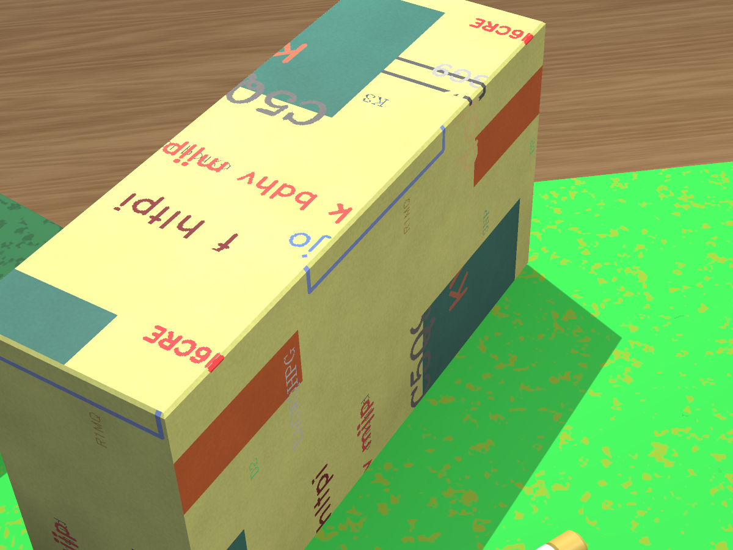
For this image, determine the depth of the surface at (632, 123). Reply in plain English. Somewhere near 209.8cm.
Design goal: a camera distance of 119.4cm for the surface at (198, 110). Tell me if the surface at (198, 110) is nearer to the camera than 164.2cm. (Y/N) N
